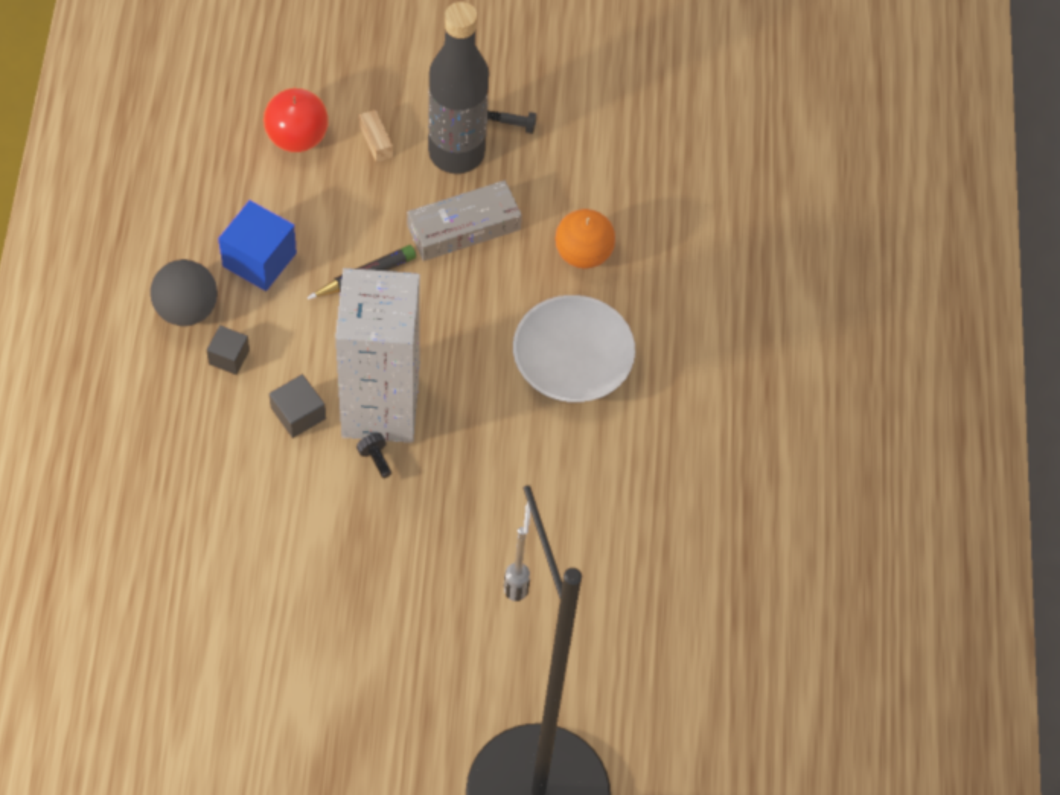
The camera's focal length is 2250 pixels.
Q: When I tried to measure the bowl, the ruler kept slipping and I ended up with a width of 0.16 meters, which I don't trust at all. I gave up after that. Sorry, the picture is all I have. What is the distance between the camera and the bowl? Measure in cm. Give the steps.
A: Real size ~ 11.9 cm
Edges: (514, 348), (634, 348)
Apparent size = 634 - 514 = 120 px
Depth = focal length * real size / apparent size = 2250 * 11.9 / 120 = 223.1 cm
